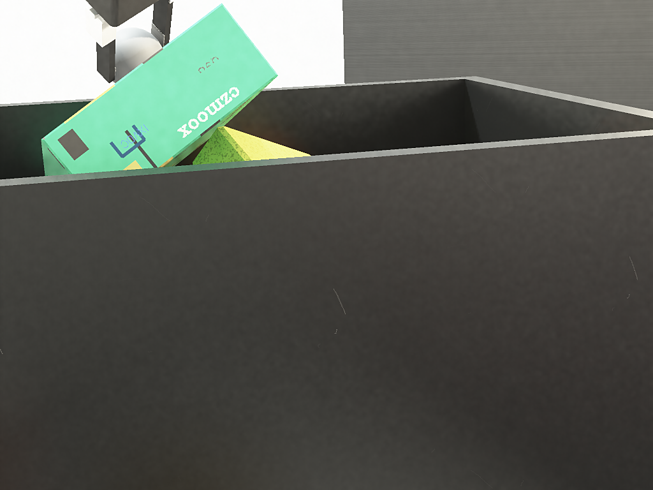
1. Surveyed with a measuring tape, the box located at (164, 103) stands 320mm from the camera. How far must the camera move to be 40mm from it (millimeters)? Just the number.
280
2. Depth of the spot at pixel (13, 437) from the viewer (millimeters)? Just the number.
280
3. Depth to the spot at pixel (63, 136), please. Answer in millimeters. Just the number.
312
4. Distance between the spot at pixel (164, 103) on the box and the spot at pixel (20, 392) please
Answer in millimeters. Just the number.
99
